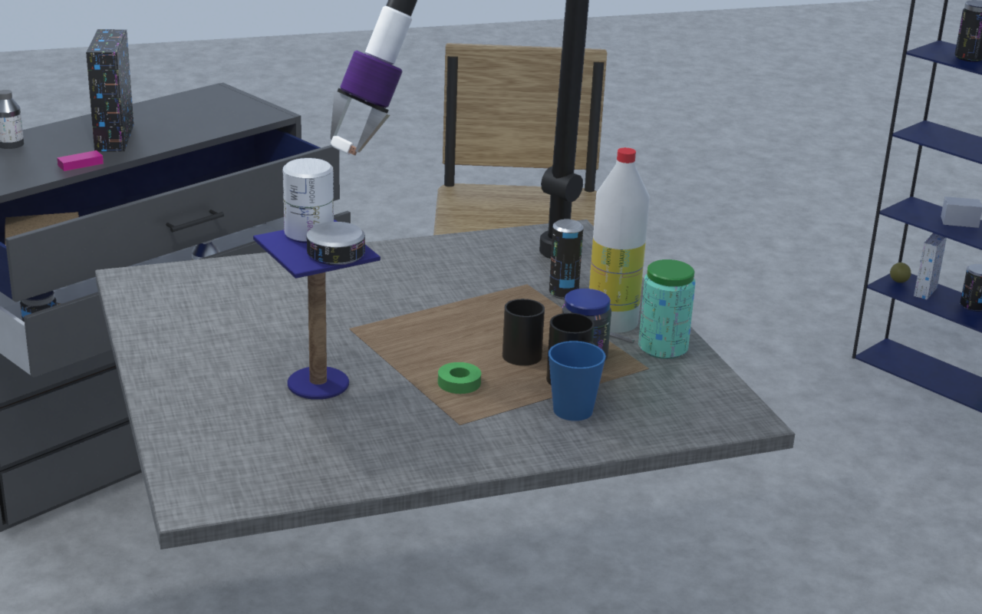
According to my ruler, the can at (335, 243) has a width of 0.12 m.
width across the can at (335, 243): 0.12 m
